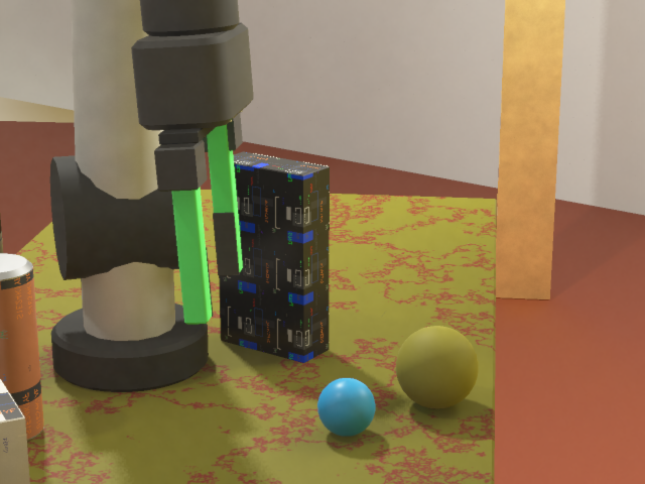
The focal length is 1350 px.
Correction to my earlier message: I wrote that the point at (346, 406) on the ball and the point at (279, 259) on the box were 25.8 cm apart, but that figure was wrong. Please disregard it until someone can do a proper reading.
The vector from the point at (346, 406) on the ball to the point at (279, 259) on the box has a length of 18.6 cm.
